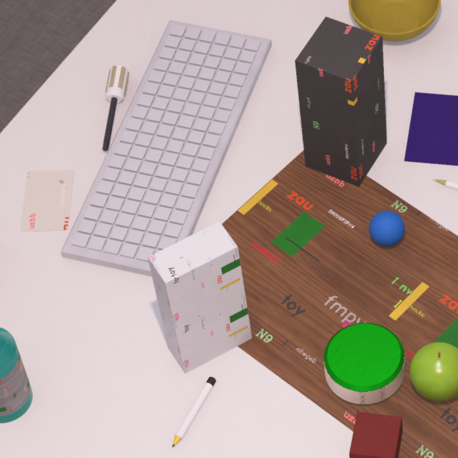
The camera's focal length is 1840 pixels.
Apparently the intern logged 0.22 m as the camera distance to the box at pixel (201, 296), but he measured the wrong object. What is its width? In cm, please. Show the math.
Depth ≈ 189.1 cm
Edges: (158, 307), (243, 288)
Span in pixels = √((243 − 158)² + (307 − 288)²) = 87 px
True span = depth × span in pixels ÷ focal length = 189.1 × 87 ÷ 1840 = 8.9 cm
